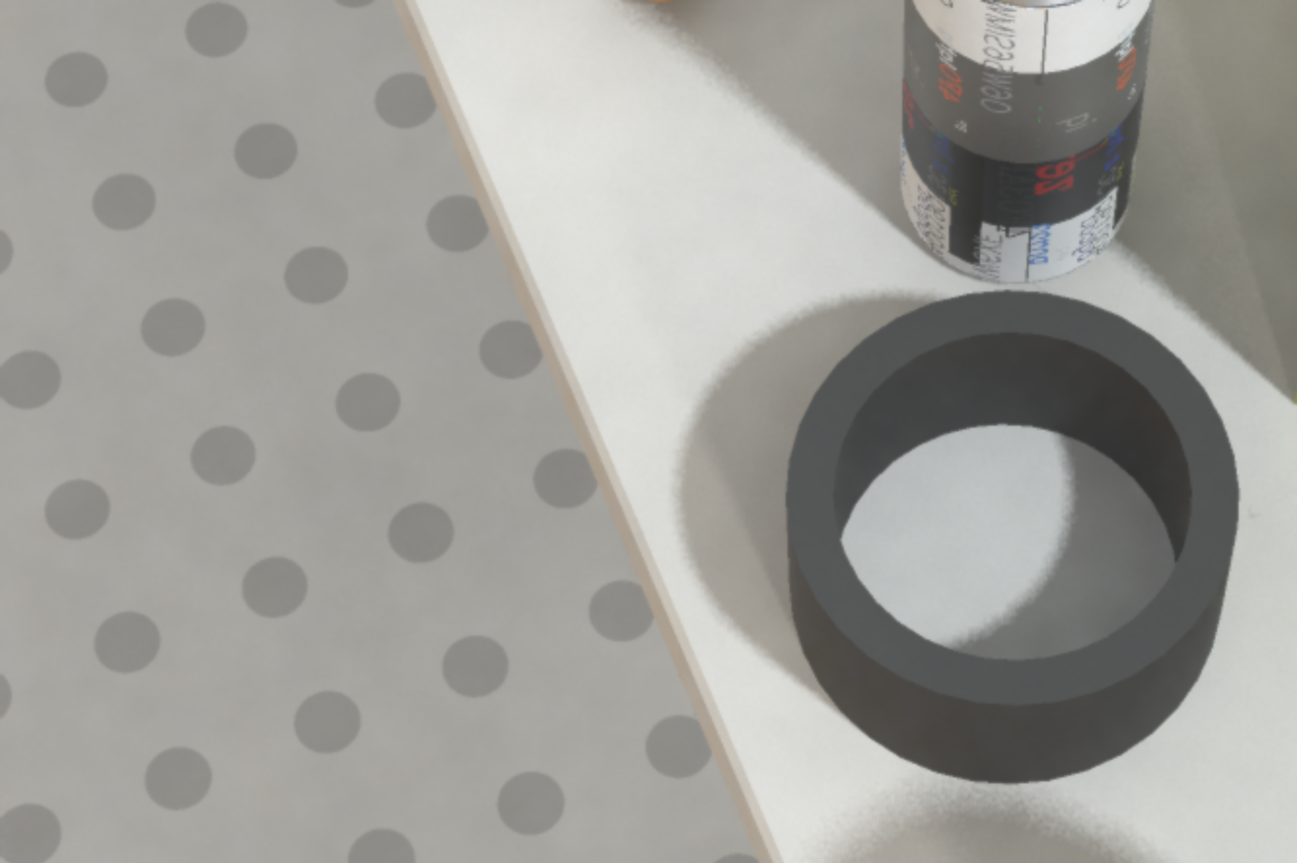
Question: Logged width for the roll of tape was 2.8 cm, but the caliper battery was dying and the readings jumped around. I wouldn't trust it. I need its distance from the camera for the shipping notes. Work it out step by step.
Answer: Real span ≈ 9.4 cm
Edges: (788, 537), (1235, 537)
Apparent span = 1235 - 788 = 447 px
Focal length ≈ 4550 px
Distance from the camera = focal length × real span / apparent span = 4550 × 9.4 / 447 = 95.7 cm
